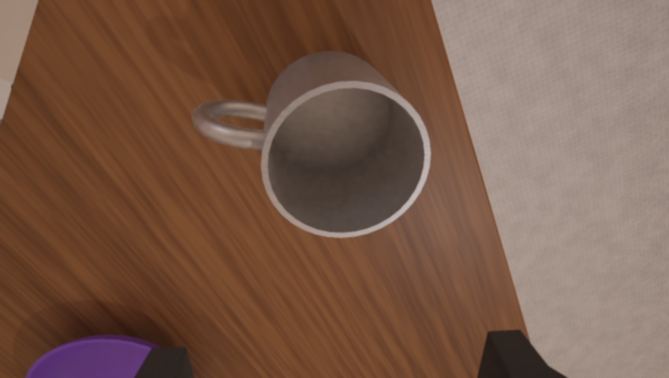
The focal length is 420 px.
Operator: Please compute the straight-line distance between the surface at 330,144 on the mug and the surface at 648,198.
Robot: 1490 mm
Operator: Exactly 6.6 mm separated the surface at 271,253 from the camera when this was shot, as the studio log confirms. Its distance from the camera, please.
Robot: About 313 mm, going by the photo. Is 6.6 mm a typo?
